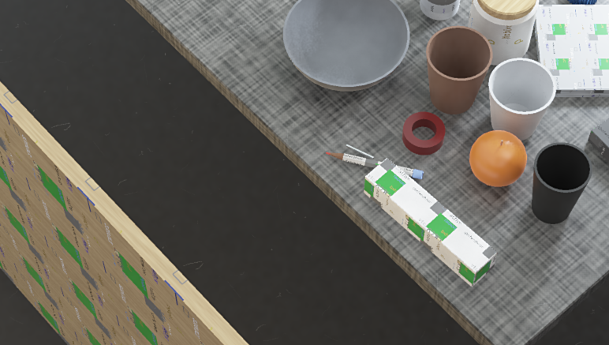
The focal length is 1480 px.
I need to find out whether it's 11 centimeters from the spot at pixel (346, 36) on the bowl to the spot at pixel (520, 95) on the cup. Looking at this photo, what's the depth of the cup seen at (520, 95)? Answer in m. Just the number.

1.93

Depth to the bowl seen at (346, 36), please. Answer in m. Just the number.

2

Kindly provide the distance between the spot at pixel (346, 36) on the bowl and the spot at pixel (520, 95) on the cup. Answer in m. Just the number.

0.25

